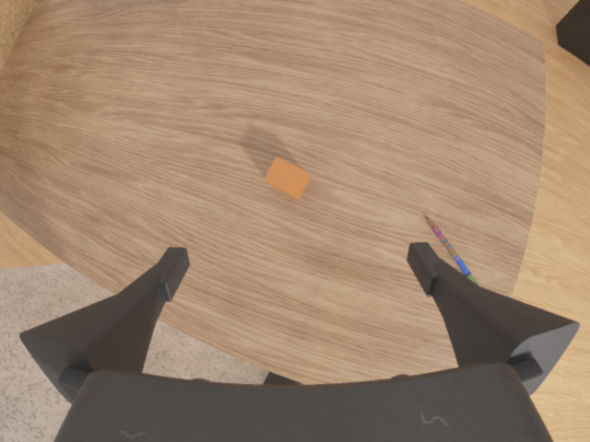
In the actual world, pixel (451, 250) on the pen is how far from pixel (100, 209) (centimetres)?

45.7

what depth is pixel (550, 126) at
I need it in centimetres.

110.7

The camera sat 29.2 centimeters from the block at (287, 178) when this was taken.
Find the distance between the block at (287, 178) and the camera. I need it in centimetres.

29.2

